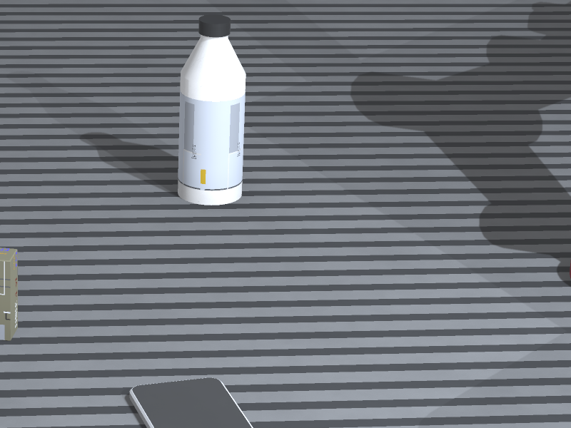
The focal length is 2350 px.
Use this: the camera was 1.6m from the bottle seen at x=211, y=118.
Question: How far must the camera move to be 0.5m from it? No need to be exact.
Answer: 1.1m

